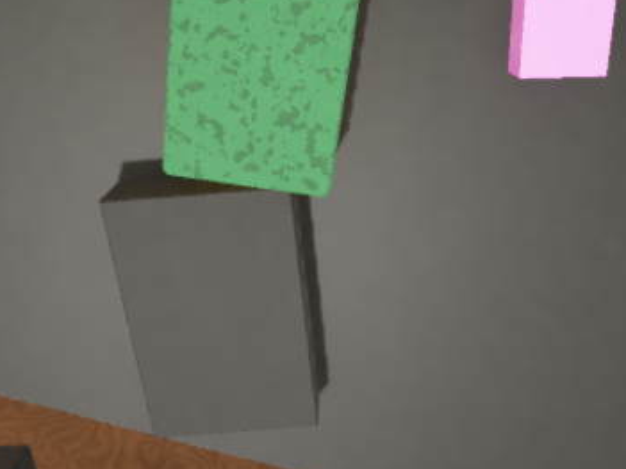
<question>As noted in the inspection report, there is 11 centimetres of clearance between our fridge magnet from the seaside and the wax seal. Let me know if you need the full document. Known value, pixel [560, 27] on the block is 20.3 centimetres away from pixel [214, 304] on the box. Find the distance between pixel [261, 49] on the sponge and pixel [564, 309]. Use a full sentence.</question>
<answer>As the crow flies, pixel [261, 49] on the sponge to pixel [564, 309] is 21.5 centimetres.</answer>
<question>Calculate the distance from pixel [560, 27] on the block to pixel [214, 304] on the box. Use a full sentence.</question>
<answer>The segment joining pixel [560, 27] on the block and pixel [214, 304] on the box has a length of 20.3 centimetres.</answer>
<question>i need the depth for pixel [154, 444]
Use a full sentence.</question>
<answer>Relative to the camera, pixel [154, 444] sits at a depth of 65.6 centimetres.</answer>
